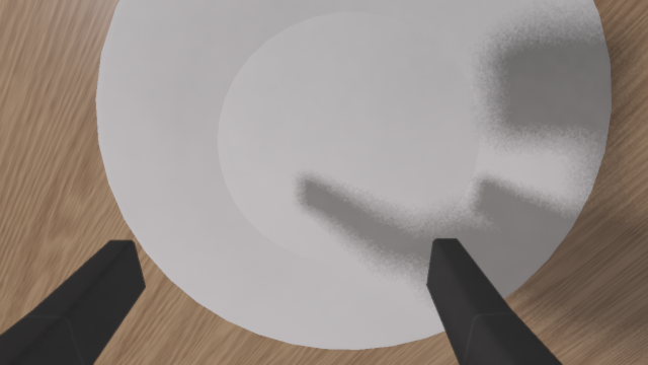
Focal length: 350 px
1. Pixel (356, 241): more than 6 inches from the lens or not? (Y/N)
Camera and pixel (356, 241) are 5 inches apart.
N
